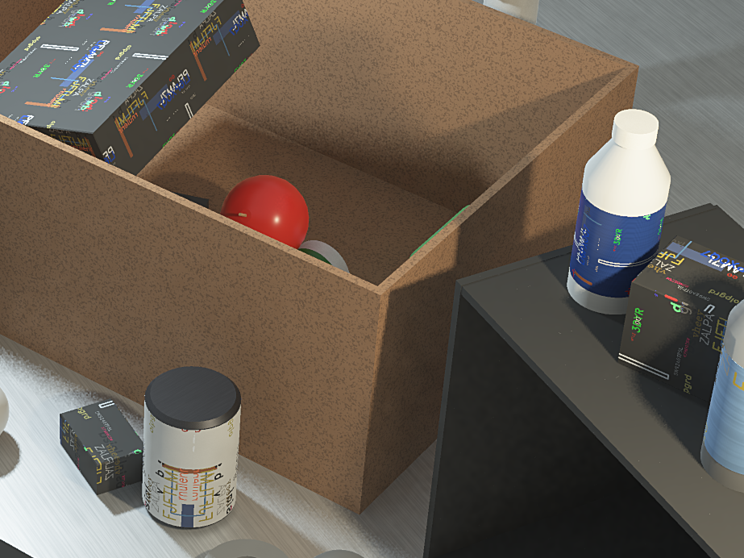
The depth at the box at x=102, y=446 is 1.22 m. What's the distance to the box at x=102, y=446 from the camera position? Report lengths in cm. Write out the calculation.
Distance = 122.0 cm (as stated)
There's nothing to calculate: the depth is 122.0 cm.
